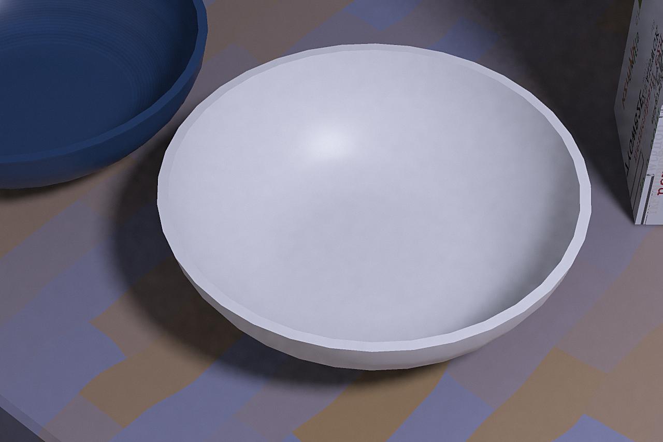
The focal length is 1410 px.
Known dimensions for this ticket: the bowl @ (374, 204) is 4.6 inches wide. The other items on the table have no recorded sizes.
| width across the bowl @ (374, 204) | 4.6 inches. |
